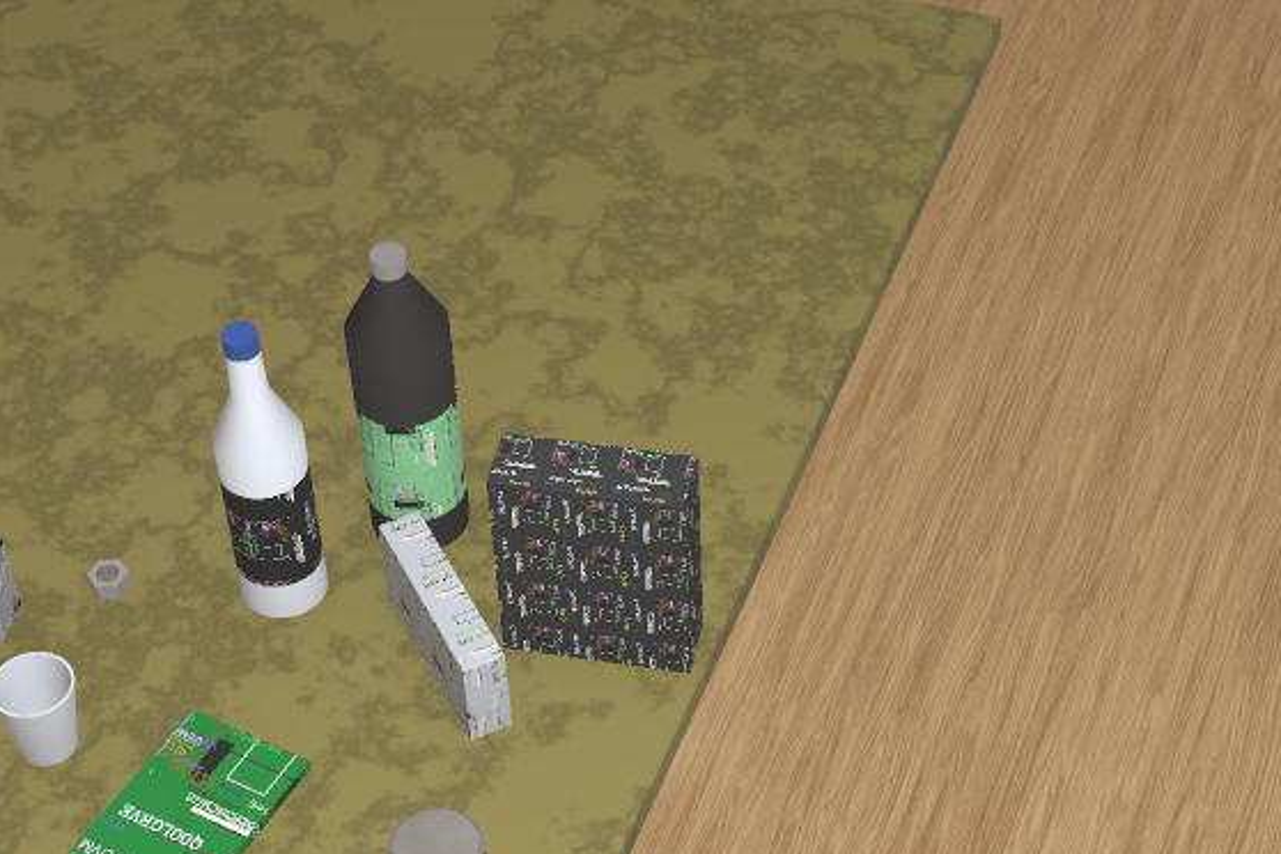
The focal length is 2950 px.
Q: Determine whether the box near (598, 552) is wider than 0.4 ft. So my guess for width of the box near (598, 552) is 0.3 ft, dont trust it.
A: yes
